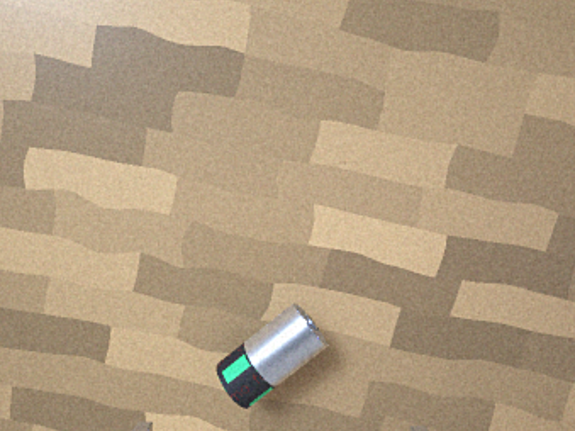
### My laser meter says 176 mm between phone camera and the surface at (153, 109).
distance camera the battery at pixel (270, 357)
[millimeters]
Depth: 171 millimeters.

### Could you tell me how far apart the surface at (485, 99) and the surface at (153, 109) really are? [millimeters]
I get 141 millimeters.

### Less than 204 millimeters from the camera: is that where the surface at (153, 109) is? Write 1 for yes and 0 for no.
1

